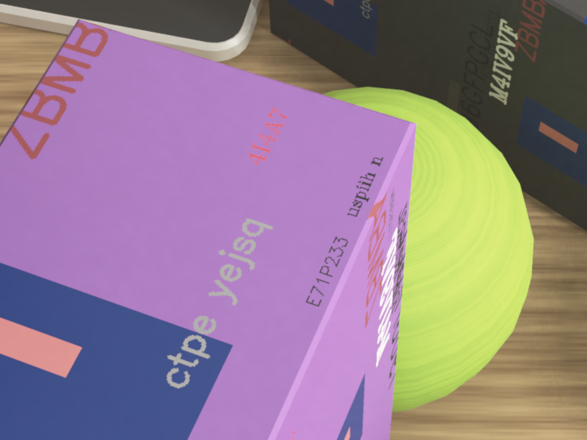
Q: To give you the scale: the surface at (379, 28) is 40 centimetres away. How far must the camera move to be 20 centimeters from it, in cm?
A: 20 centimeters
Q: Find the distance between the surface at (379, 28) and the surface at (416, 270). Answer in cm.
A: 10.7 centimeters
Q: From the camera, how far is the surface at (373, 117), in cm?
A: 22.8 centimeters
